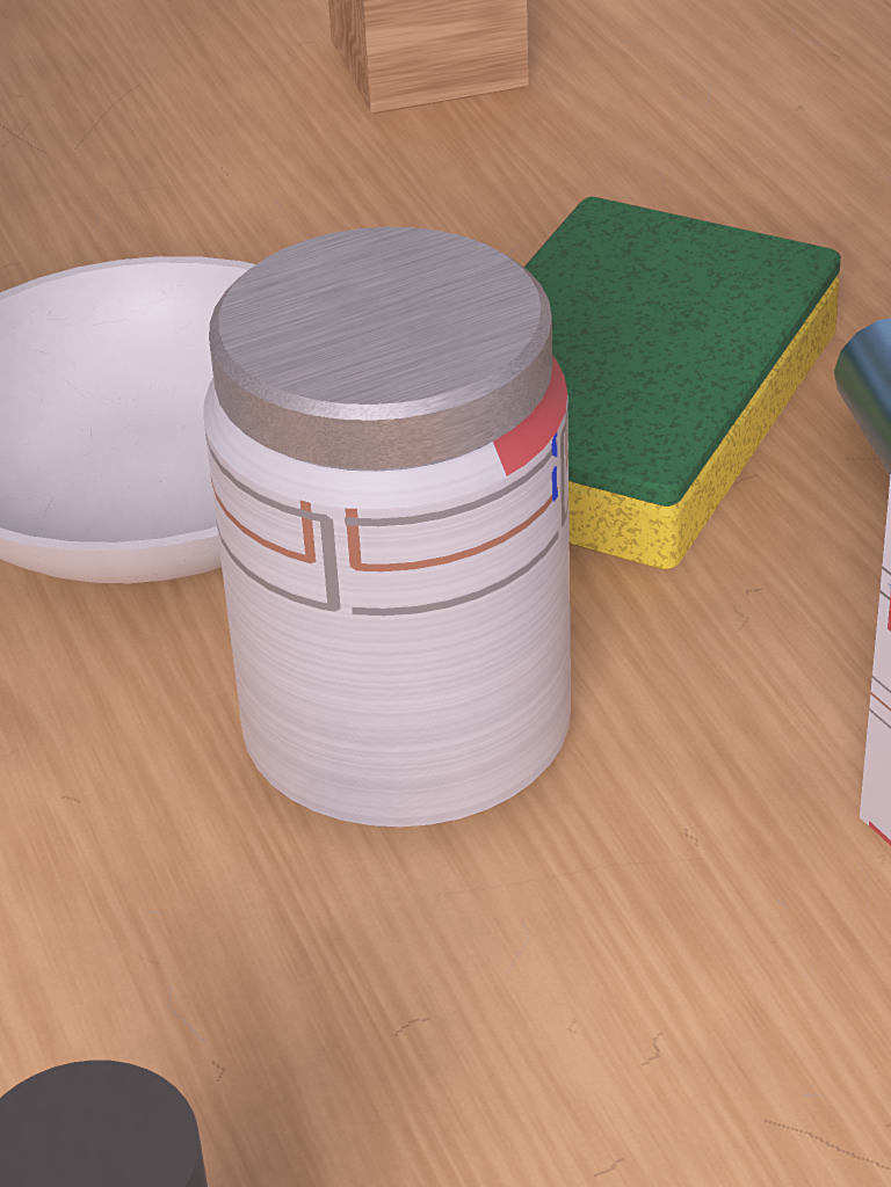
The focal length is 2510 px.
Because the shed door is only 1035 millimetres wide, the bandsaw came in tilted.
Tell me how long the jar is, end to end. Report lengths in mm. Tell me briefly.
121 millimetres, roughly.
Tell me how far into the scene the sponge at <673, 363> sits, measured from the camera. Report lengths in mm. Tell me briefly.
It's about 604 millimetres away.
